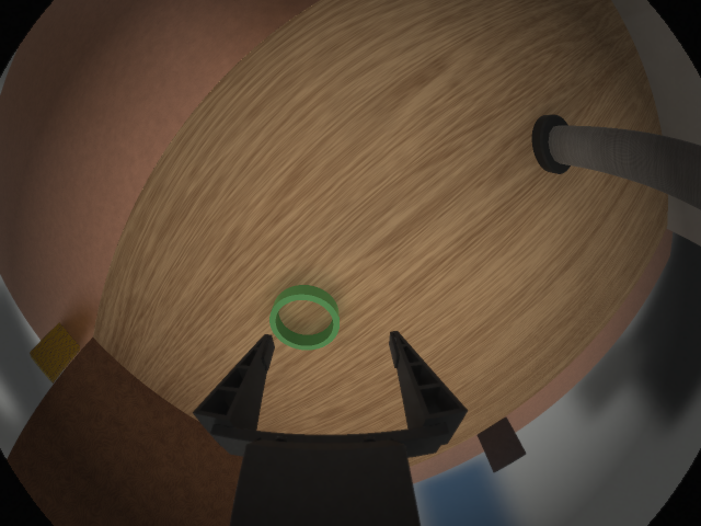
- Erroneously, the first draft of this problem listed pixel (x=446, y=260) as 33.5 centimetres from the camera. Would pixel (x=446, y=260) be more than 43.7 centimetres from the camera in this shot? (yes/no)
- No.
